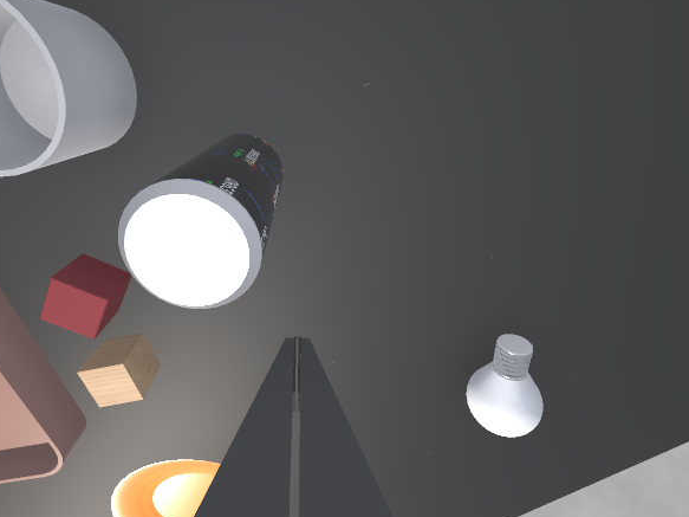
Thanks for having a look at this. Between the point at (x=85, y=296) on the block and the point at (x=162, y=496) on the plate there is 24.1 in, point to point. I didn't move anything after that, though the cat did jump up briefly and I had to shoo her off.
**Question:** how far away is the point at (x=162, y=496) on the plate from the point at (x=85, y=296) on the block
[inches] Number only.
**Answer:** 24.1

